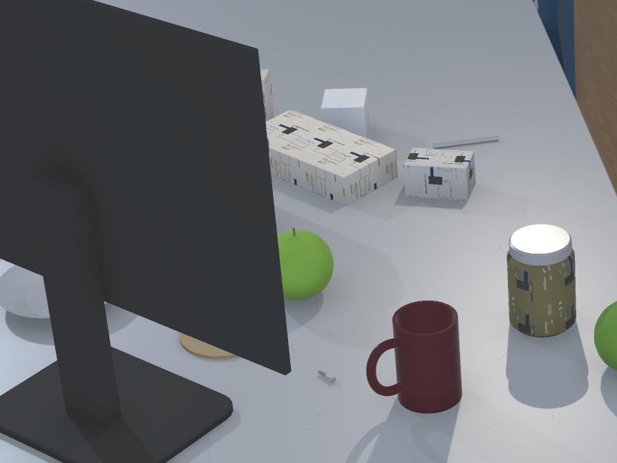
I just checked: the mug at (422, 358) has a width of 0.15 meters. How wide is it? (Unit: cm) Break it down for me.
True size = 15.0 cm (from the question)
Answer: 15.0 cm
